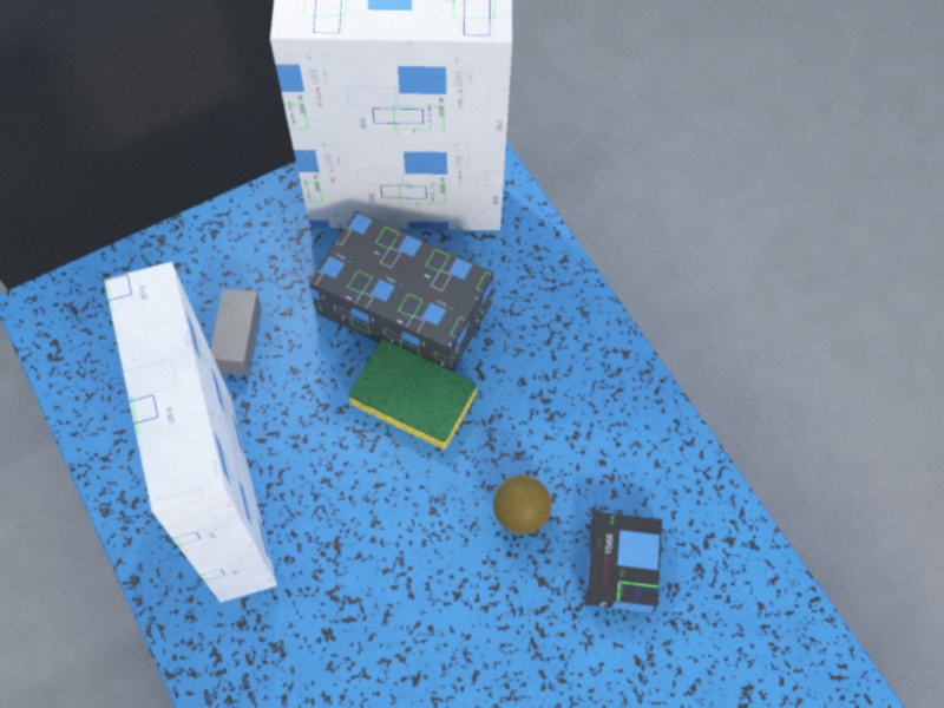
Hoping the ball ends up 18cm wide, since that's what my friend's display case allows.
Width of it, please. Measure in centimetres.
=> I'd estimate 5.5cm.
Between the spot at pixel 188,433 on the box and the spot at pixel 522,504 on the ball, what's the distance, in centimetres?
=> I'd say 34.8cm.
